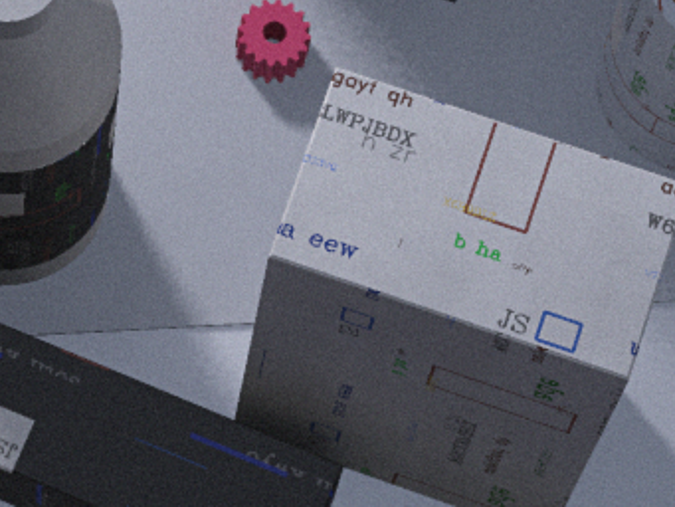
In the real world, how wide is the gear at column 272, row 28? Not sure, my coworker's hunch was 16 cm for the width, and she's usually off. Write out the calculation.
Distance from the camera: about 126.9 cm
Edges: (236, 40), (309, 40)
Size in pixels = 309 - 236 = 73 px
Focal length: about 4010 px
True size = distance from the camera * size in pixels / focal length = 126.9 * 73 / 4010 = 2.3 cm
